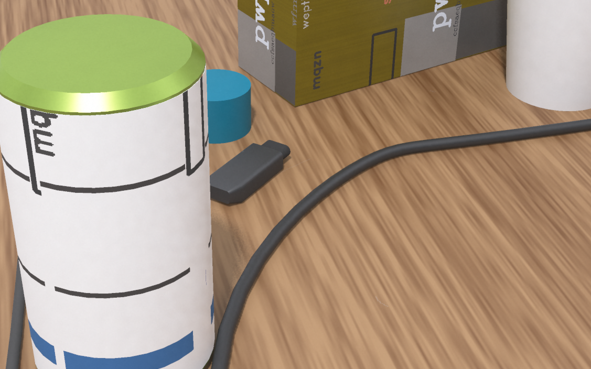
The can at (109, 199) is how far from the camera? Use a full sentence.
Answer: The z-distance from the camera to the can at (109, 199) is 0.294 m.
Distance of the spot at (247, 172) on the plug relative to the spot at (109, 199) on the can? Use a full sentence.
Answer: A straight line from the spot at (109, 199) on the can to the spot at (247, 172) on the plug would be 0.167 m long.
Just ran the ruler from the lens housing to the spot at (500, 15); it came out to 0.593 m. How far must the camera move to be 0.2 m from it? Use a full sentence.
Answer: Going by the figure you gave, it's 0.393 m.
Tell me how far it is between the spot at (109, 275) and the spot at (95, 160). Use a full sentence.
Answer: A straight line from the spot at (109, 275) to the spot at (95, 160) would be 0.042 m long.
